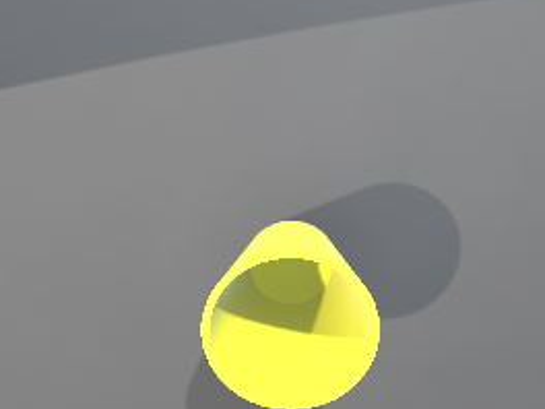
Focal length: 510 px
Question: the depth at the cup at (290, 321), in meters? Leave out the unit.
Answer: 0.266

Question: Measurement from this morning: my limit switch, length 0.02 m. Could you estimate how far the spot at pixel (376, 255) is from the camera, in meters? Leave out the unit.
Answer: 0.277

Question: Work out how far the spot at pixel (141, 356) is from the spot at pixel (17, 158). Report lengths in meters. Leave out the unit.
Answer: 0.128

